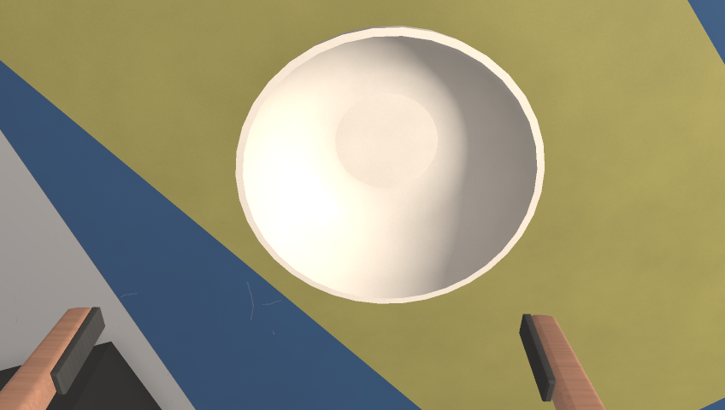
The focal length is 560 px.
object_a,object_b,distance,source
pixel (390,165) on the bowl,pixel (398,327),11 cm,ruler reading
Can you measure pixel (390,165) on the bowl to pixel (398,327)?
11 cm.

